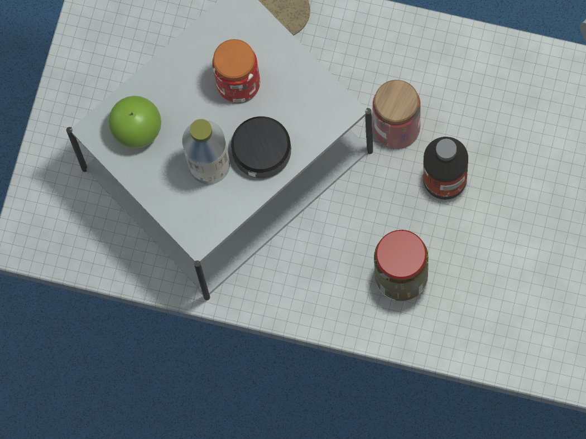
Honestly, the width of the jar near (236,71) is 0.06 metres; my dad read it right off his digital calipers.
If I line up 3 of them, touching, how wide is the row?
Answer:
0.18 metres
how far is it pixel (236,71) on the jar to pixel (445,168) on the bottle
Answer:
0.34 metres
